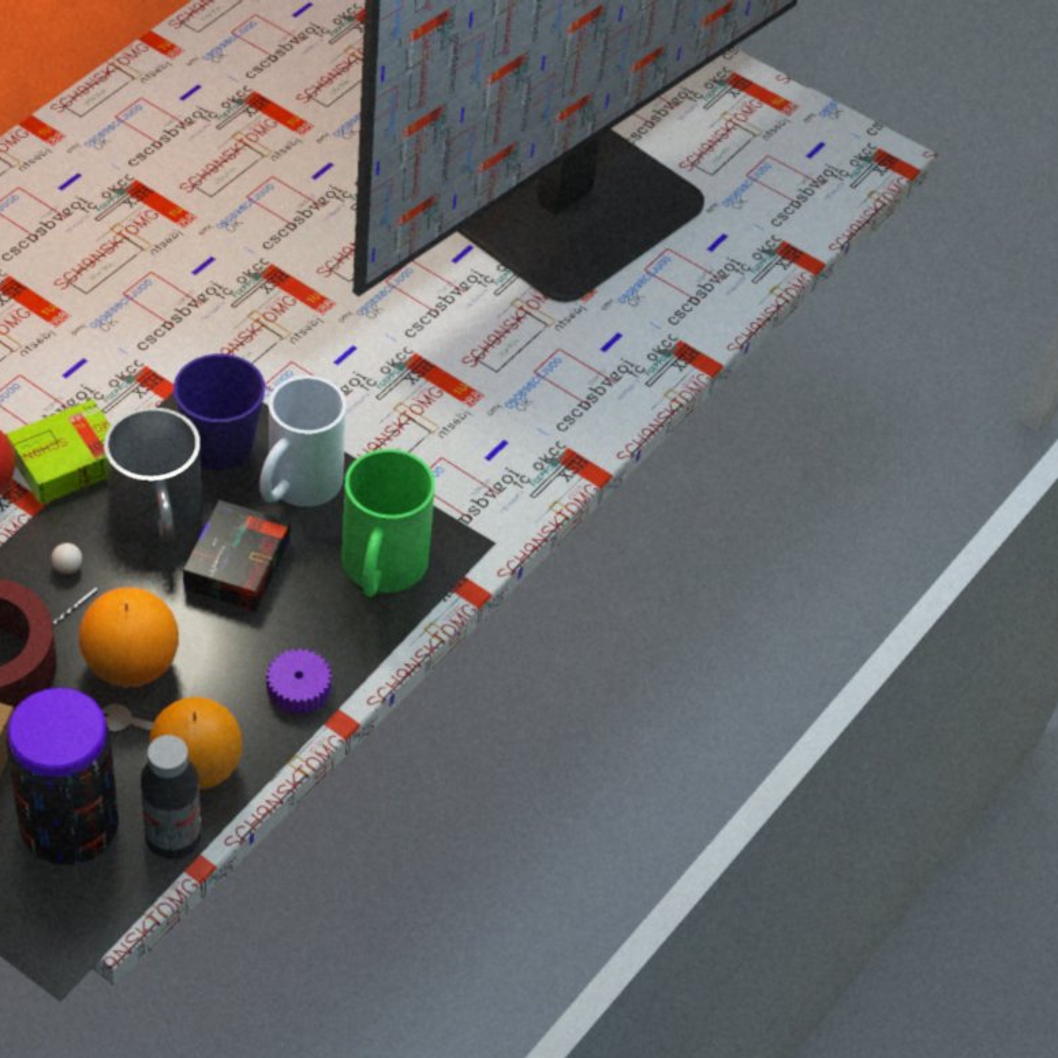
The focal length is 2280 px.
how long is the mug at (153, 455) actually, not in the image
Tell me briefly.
That's around 0.11 metres.
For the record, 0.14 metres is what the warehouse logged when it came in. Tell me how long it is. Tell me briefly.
0.14 metres end to end.
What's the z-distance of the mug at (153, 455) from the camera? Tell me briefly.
2.55 metres from the camera.
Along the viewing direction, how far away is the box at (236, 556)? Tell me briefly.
It's 2.45 metres away.
